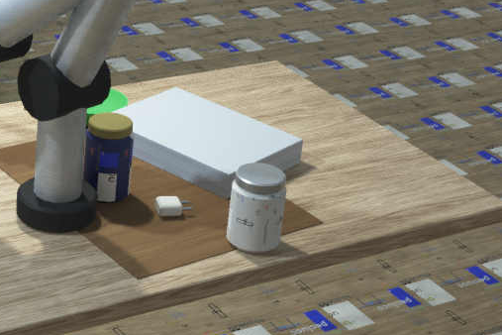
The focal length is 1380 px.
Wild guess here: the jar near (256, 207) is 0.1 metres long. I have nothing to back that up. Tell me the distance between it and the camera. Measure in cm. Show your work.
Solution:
Real size: about 11.8 cm
Edge pixels: (251, 252), (262, 163)
Size in the image = sqrt((262 - 251)^2 + (252 - 163)^2) = 90 px
Depth = focal length * real size / size in the image = 1380 * 11.8 / 90 = 180.9 cm
